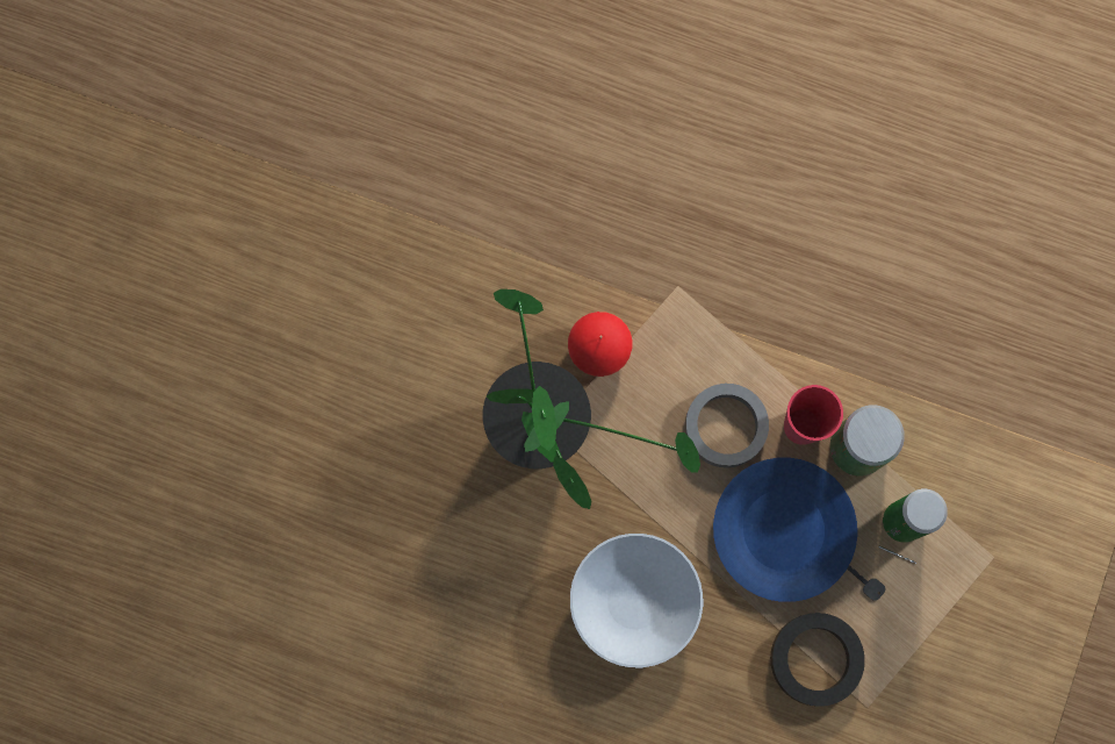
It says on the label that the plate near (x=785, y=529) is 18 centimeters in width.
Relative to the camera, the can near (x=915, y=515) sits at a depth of 204 centimeters.
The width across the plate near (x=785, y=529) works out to 18 centimeters.
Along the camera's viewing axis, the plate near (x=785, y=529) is 216 centimeters out.
